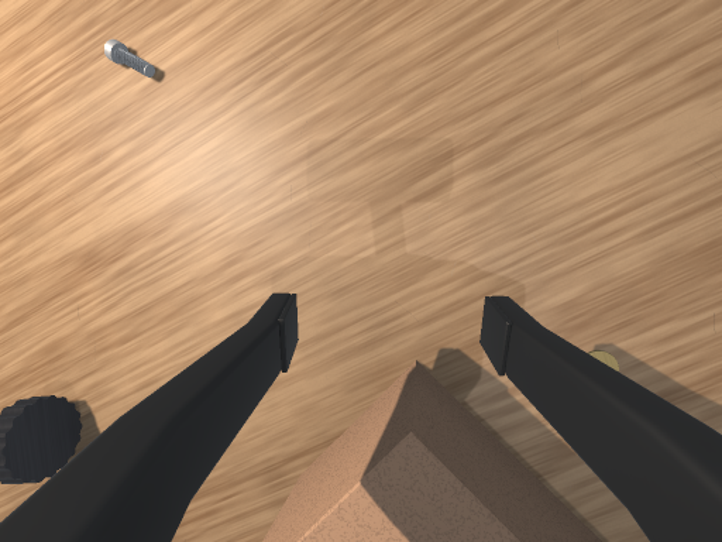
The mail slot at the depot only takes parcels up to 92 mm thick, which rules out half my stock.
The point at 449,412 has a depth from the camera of 176 mm.
